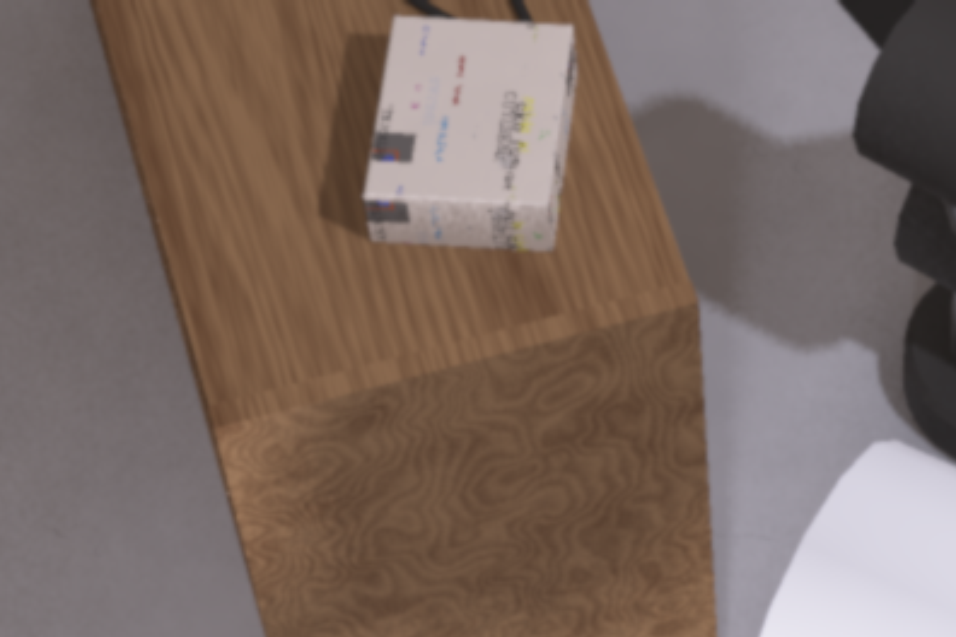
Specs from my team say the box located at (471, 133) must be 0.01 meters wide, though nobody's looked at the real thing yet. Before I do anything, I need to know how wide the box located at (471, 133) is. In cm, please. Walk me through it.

Distance from the camera ≈ 150.1 cm
Edges: (376, 127), (566, 138)
Span in the image = √((566 - 376)² + (138 - 127)²) = 190 px
Focal length ≈ 3870 px
Real span = distance from the camera × span in the image / focal length = 150.1 × 190 / 3870 = 7.4 cm
